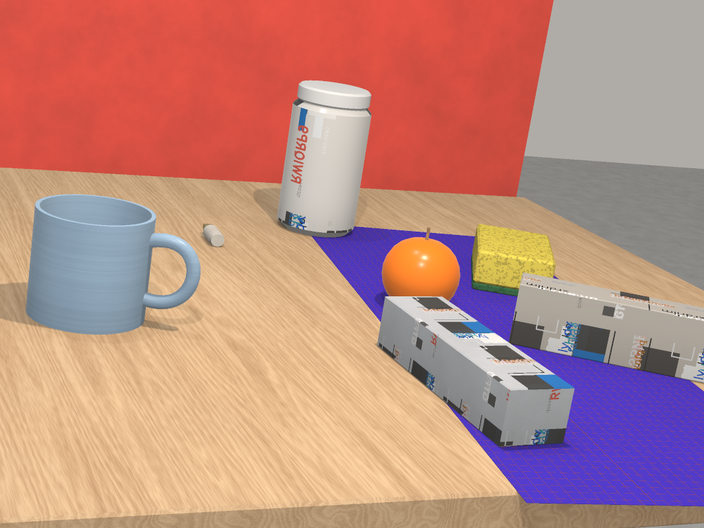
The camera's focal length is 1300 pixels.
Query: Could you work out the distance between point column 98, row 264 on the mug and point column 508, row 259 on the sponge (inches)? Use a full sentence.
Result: A straight line from point column 98, row 264 on the mug to point column 508, row 259 on the sponge would be 15.6 in long.
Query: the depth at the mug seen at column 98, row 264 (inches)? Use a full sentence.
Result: In camera coordinates, the mug seen at column 98, row 264 has a depth of 34.3 in.
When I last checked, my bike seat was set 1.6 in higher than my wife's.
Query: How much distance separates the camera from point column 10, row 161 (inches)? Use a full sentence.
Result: Point column 10, row 161 has a depth from the camera of 52.8 in.
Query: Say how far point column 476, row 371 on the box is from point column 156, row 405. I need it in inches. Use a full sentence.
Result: The vector from point column 476, row 371 on the box to point column 156, row 405 has a length of 8 in.
